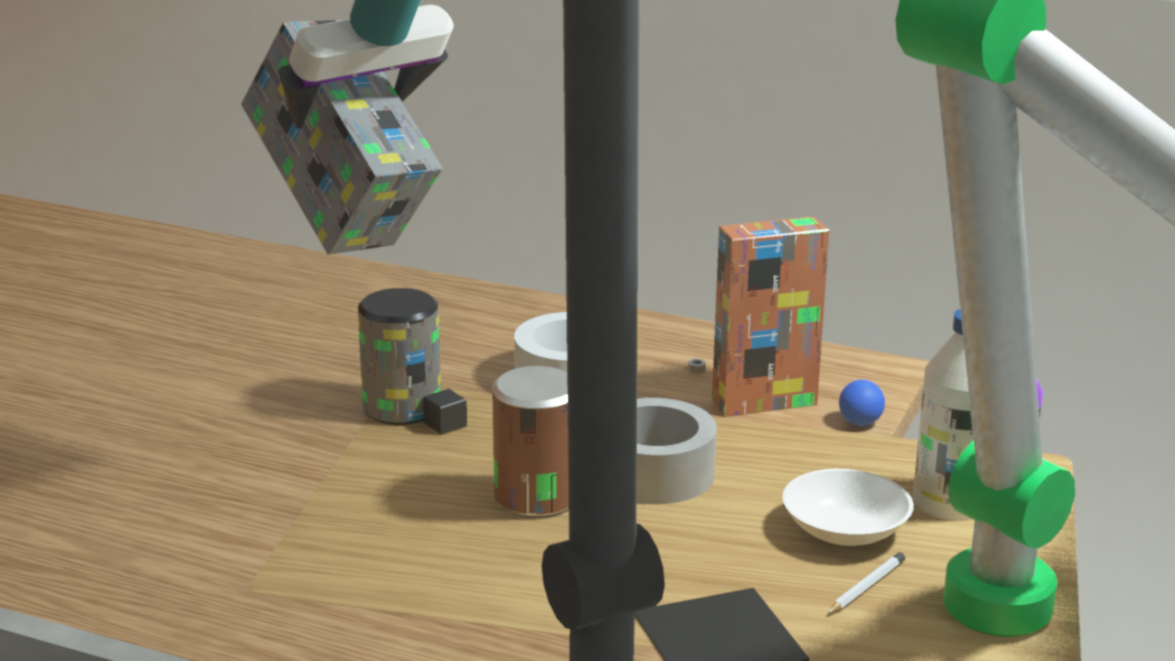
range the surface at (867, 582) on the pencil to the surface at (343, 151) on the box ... 0.5m
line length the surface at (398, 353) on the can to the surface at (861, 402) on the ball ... 0.4m
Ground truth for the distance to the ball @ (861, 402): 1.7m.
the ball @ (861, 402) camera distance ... 1.7m
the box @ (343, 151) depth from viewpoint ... 1.5m
